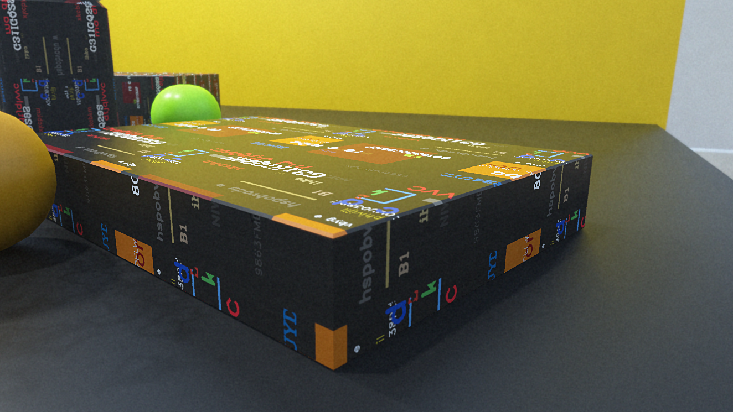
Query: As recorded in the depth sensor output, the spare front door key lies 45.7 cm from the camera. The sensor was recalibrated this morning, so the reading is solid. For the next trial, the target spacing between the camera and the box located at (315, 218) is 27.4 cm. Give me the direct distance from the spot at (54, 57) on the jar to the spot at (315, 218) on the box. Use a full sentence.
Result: A string stretched from the spot at (54, 57) on the jar to the spot at (315, 218) on the box would measure 31.2 cm.
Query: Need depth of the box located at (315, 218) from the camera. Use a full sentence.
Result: The z-distance from the camera to the box located at (315, 218) is 13.9 cm.
